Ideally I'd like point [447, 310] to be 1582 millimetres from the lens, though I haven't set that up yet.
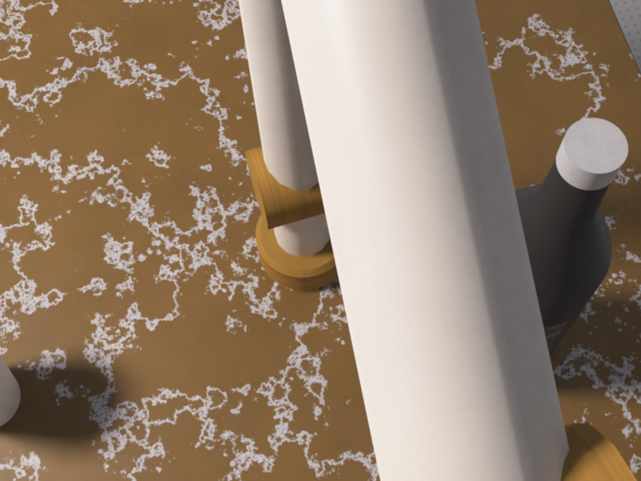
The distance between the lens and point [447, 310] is 192 millimetres.
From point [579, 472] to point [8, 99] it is 715 millimetres.
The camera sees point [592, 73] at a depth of 817 millimetres.
